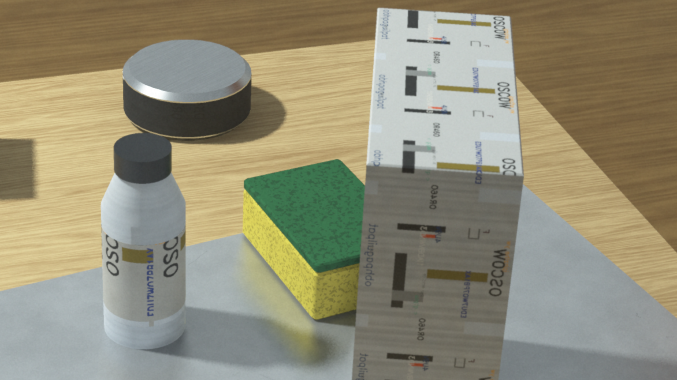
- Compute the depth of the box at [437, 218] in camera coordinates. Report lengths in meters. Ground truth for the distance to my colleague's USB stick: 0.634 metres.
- 0.724 metres
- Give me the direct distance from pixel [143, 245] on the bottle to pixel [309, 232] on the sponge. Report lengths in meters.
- 0.111 metres
